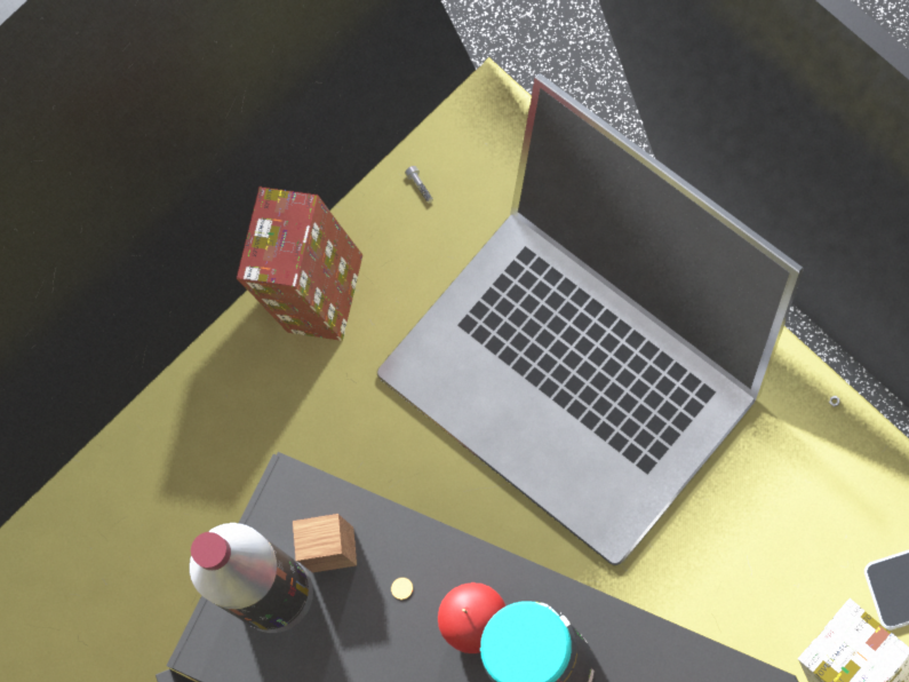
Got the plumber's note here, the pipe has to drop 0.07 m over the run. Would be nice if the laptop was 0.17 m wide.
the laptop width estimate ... 0.34 m.
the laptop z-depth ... 2.41 m.
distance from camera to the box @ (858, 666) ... 2.11 m.
